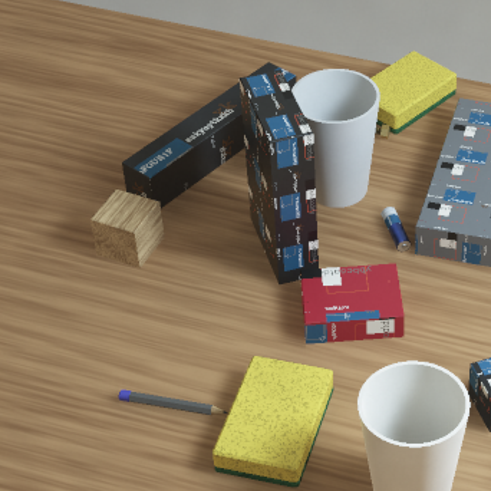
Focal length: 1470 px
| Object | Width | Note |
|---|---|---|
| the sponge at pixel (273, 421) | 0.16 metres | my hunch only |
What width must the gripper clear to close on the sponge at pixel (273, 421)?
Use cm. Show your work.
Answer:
Distance from the camera ≈ 120.4 cm
Endpoints: (232, 405), (315, 435)
Size in the image = √((315 − 232)² + (435 − 405)²) = 88 px
True size = distance from the camera × size in the image ÷ focal length = 120.4 × 88 ÷ 1470 = 7.2 cm
